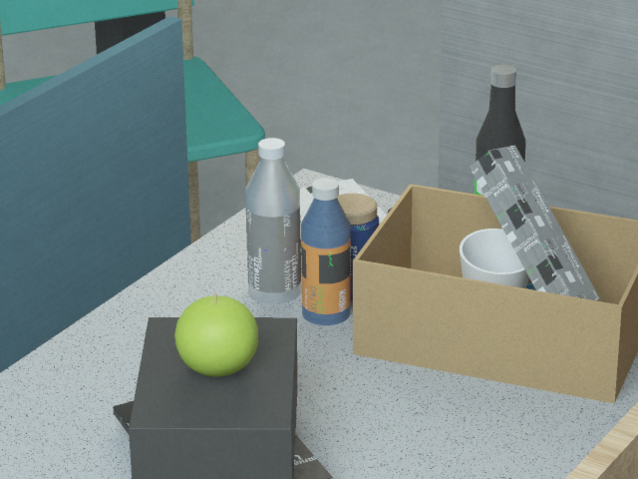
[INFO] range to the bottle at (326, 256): 7.5 ft.
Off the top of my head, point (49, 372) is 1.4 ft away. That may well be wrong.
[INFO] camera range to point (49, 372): 7.3 ft.
